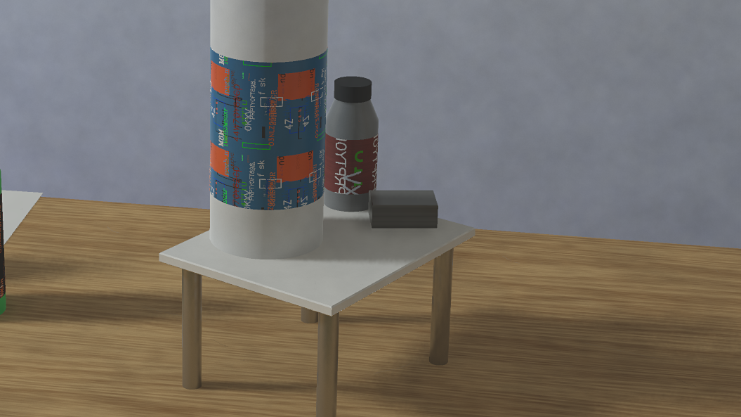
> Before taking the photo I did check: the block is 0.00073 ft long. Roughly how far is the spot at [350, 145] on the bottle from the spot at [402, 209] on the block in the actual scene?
0.2 ft.
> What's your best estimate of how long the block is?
It looks closer to 0.2 ft, so I'd double-check that 0.00073 ft.
